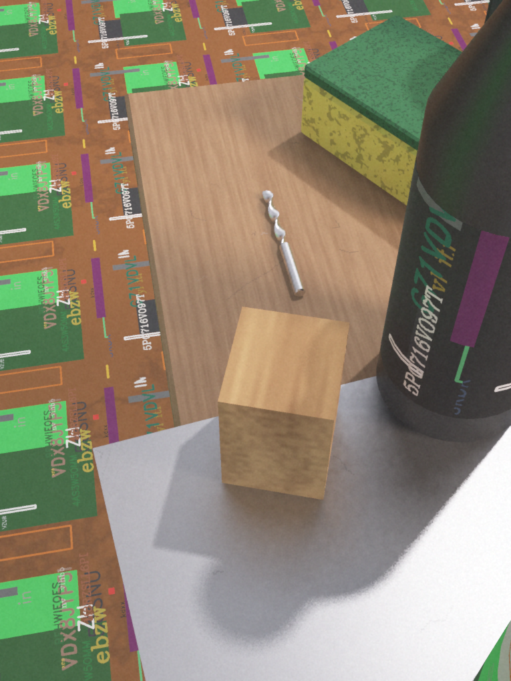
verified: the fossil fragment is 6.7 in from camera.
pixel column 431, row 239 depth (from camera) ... 9.8 in
